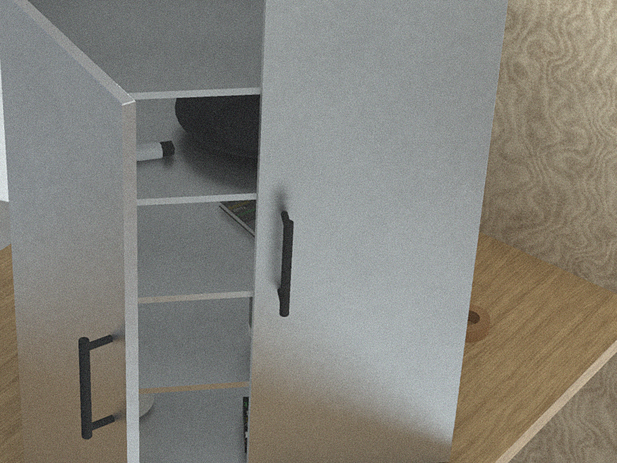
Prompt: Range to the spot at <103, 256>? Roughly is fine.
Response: approx. 1.8 m

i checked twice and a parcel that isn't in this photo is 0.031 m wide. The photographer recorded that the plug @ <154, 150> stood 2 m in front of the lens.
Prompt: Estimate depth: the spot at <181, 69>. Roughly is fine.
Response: approx. 1.9 m

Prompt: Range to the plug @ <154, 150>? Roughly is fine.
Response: 2 m

